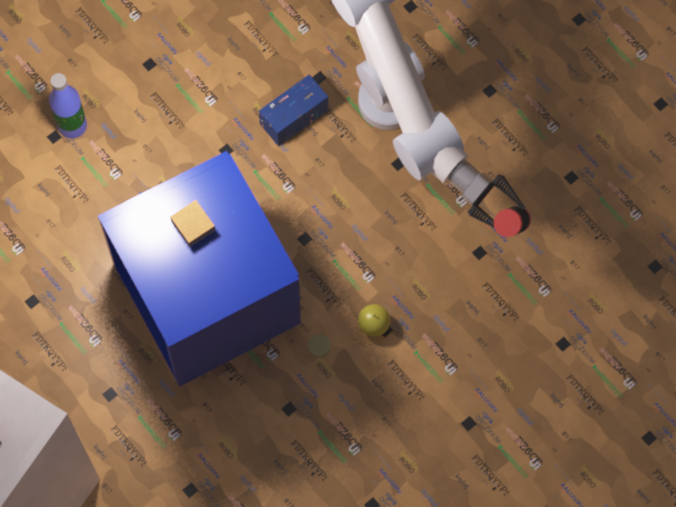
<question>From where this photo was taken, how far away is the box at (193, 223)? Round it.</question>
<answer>12 ft</answer>
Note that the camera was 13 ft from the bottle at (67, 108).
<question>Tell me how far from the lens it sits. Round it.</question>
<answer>13 ft</answer>
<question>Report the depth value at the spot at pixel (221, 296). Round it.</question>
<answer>12 ft</answer>
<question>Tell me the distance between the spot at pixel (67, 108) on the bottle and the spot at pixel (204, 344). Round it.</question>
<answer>2 ft</answer>
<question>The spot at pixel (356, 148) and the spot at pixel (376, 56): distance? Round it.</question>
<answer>1 ft</answer>
